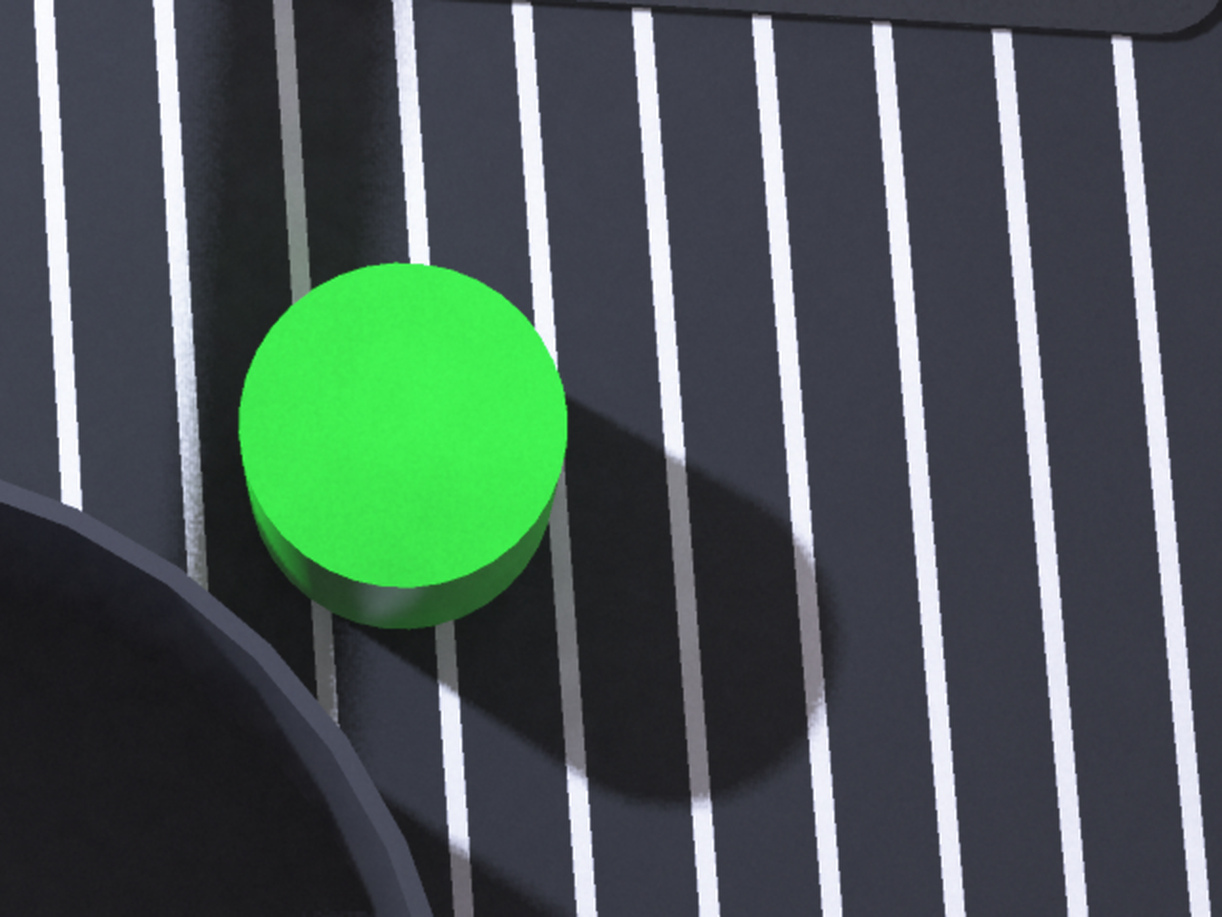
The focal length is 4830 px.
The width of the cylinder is 5.1 cm.
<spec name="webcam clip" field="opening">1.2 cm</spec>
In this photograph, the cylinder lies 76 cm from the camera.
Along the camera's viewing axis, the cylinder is 76 cm out.
